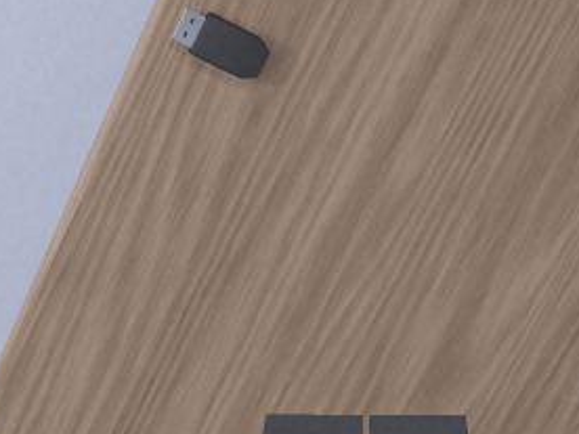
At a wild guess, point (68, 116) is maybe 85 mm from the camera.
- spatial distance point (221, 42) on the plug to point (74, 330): 146 mm
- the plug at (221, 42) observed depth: 383 mm
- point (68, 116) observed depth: 1316 mm
